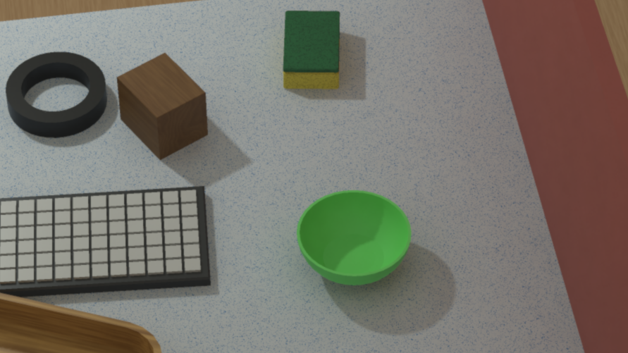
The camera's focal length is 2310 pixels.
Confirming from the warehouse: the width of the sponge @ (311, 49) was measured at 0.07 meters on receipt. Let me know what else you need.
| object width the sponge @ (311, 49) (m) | 0.07 |
